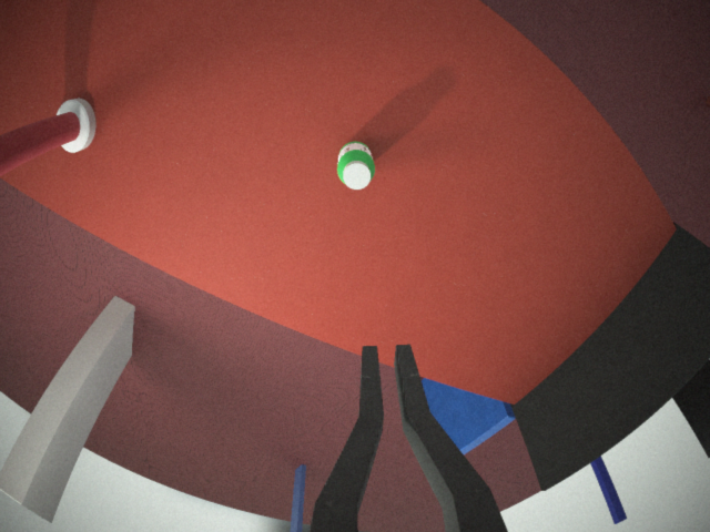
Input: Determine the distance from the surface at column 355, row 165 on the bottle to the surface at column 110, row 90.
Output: ~40.8 cm.
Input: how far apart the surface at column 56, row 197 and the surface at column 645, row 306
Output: ~123.5 cm.
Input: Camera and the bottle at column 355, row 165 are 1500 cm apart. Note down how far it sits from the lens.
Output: I think there's been a mix-up: it looks like 34.1 cm, not 1500 cm.
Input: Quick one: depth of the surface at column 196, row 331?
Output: ~154.5 cm.
